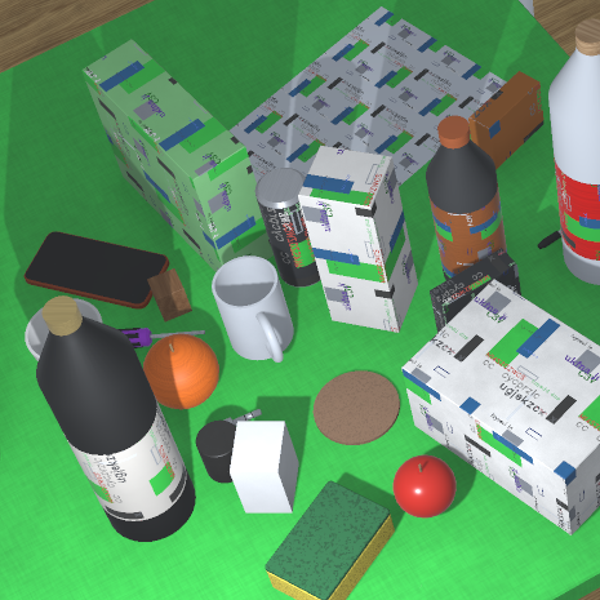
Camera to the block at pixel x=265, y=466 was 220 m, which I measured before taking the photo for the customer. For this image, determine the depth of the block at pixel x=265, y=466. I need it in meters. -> It looks closer to 1.7 m, so I'd double-check that 220 m.
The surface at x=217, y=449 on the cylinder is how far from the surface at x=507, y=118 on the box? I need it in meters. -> 0.48 m.
